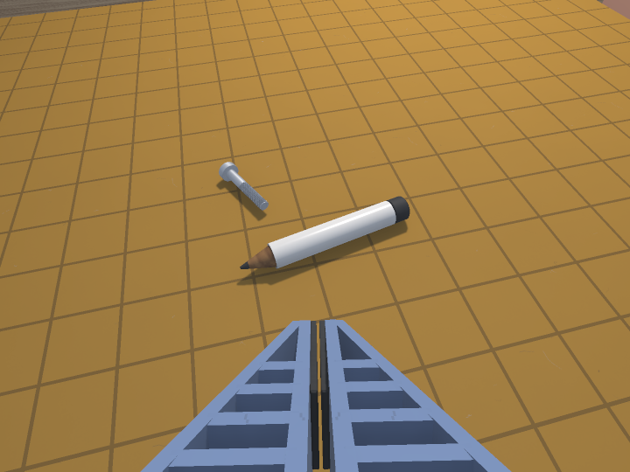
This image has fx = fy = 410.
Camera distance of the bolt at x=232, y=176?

0.247 metres

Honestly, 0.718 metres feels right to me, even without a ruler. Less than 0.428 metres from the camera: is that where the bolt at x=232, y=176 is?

yes

